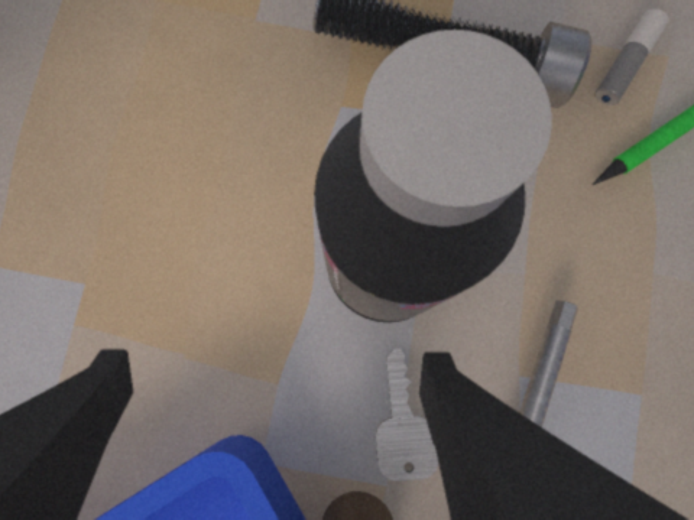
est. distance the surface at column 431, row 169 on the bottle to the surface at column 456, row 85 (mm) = 15
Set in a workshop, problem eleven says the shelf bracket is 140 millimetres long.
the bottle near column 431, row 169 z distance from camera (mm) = 85
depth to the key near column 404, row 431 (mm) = 211
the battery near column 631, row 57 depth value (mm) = 231
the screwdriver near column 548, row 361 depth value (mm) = 204
